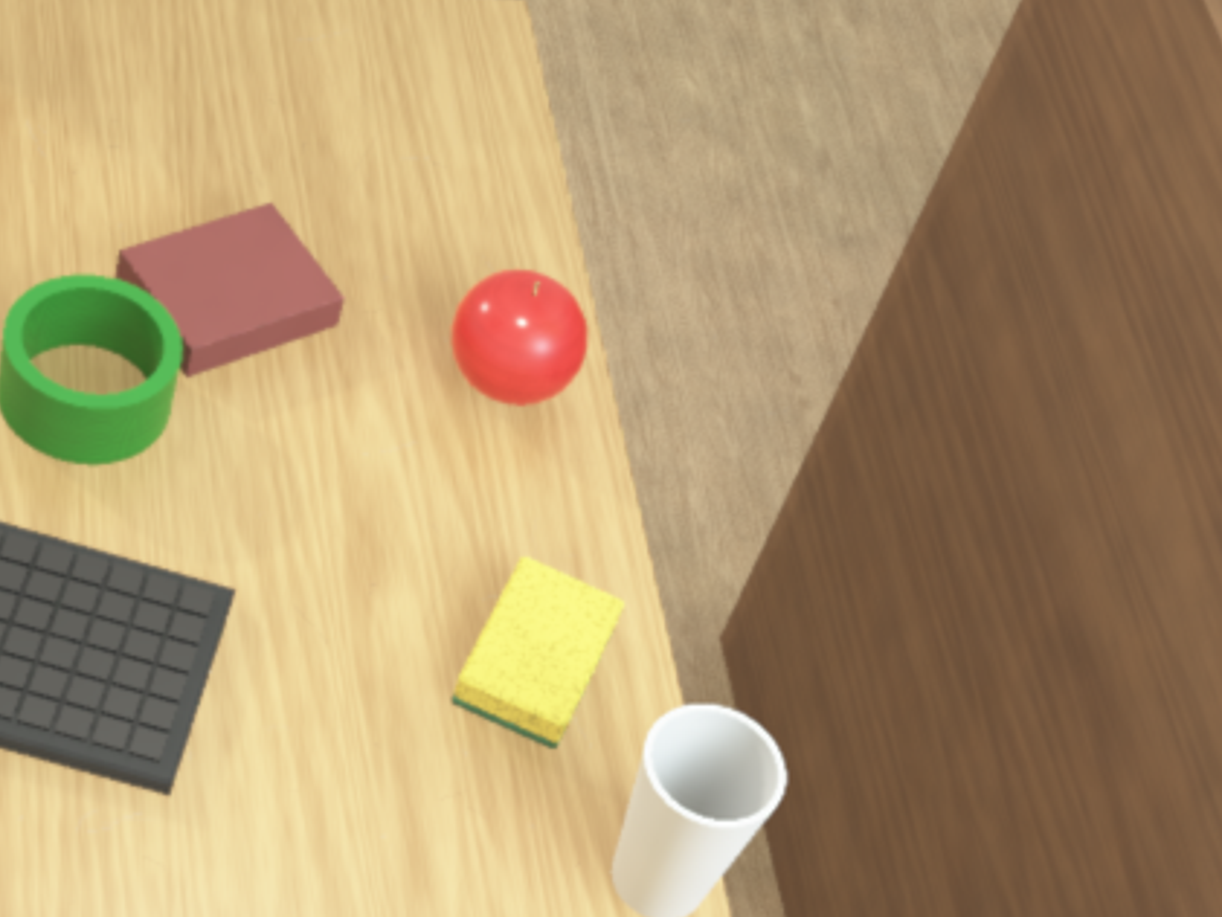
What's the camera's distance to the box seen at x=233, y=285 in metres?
1.6 m

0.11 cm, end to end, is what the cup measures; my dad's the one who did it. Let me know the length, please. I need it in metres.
0.11 cm can't be right. It looks like about 0.11 m.

